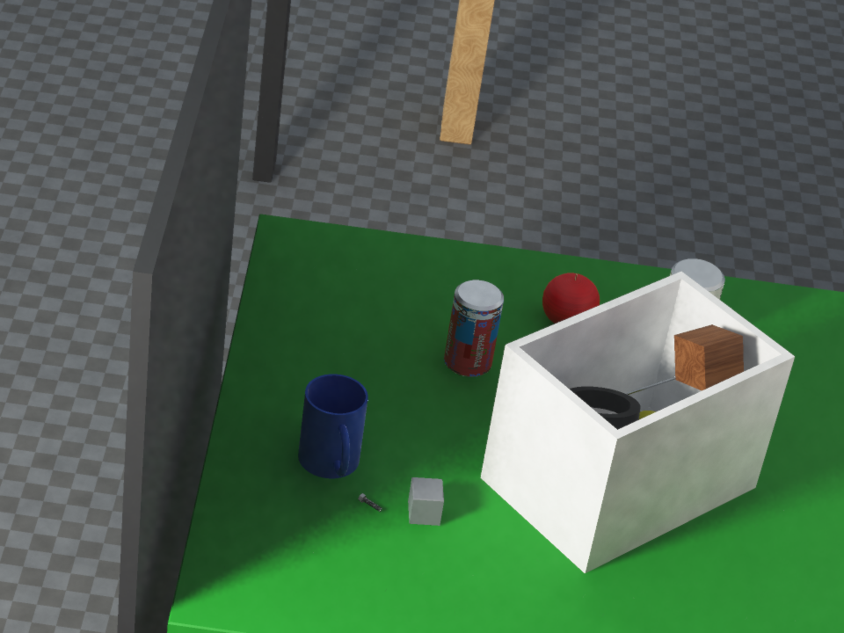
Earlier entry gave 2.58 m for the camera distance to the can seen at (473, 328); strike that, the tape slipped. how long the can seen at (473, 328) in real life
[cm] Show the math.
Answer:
Depth ≈ 278.6 cm
Opposite edges: (465, 376), (481, 280)
Size in pixels = √((481 - 465)² + (376 - 280)²) = 97 px
Focal length ≈ 2070 px
True size = depth × size in pixels / focal length = 278.6 × 97 / 2070 = 13.1 cm
